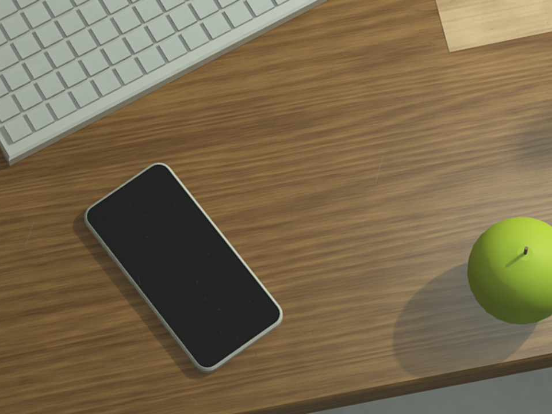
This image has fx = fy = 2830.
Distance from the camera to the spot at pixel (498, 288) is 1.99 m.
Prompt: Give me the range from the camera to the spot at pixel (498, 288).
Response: The depth is 1.99 m.

